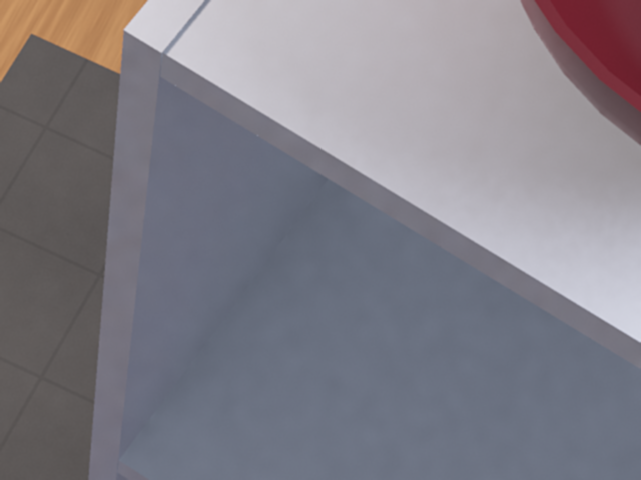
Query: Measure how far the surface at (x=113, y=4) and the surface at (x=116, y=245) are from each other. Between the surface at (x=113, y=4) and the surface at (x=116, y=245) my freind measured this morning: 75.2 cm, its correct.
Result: 75.2 cm.
